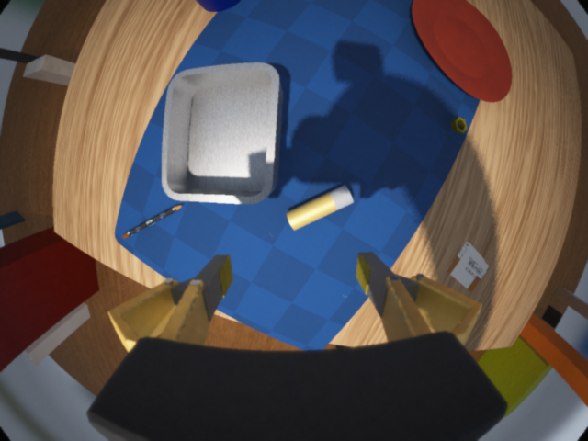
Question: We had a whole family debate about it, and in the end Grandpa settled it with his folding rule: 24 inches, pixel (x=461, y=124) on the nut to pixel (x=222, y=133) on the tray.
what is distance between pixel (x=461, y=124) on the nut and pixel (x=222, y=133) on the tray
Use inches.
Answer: The answer is 24 inches.

